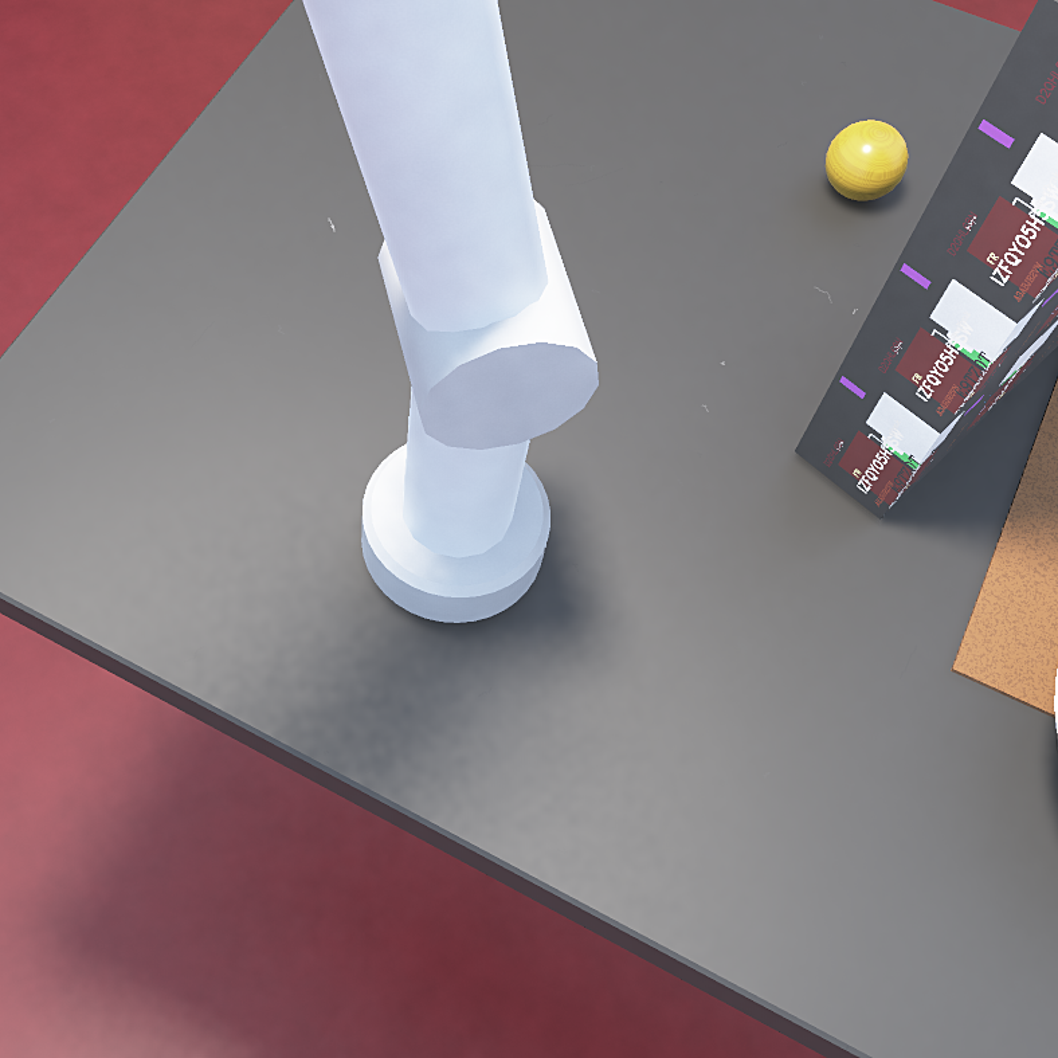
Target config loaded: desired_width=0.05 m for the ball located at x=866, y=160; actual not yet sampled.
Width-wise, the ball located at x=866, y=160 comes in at 0.041 m.
